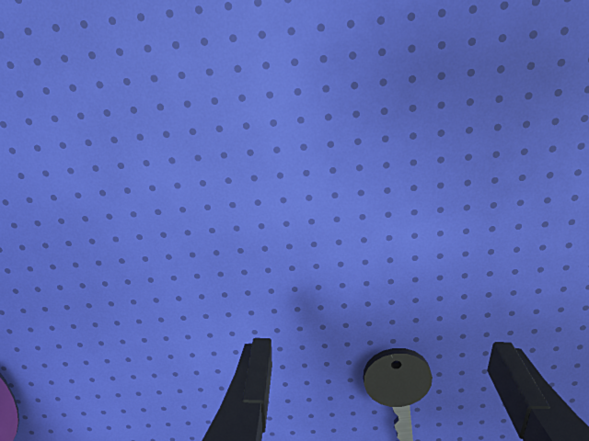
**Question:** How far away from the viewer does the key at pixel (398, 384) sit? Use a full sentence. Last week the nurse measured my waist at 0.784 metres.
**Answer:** The distance from the camera to the key at pixel (398, 384) is 0.179 metres.

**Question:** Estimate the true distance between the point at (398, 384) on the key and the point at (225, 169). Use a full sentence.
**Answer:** A string stretched from the point at (398, 384) on the key to the point at (225, 169) would measure 0.105 metres.

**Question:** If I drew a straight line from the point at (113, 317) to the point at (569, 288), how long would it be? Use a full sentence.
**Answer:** From the point at (113, 317) to the point at (569, 288) it is 0.167 metres.

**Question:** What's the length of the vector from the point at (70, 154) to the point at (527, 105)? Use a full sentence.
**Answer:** Between the point at (70, 154) and the point at (527, 105), the distance is 0.146 metres.

